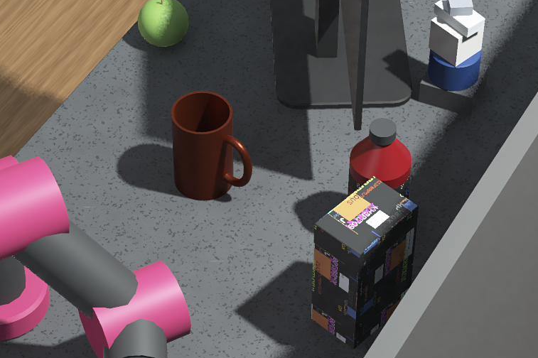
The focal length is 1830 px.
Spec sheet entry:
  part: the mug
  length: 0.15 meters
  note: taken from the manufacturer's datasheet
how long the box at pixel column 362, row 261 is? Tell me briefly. 0.23 meters.
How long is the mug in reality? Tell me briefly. 0.15 meters.
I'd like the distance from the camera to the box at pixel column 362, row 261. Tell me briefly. 2.28 meters from the camera.
